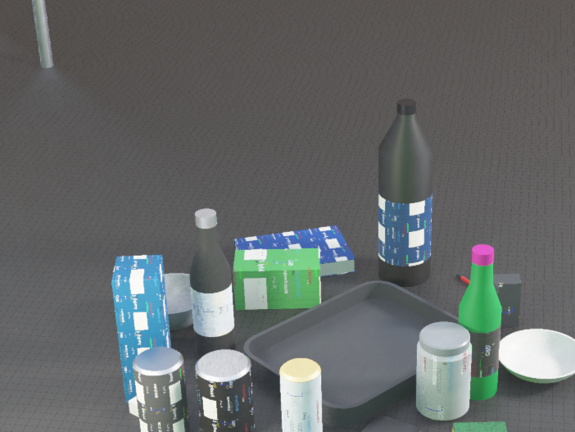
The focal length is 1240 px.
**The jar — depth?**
1.69 metres.

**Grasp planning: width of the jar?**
0.07 metres.

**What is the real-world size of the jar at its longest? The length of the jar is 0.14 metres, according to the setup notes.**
0.14 metres.

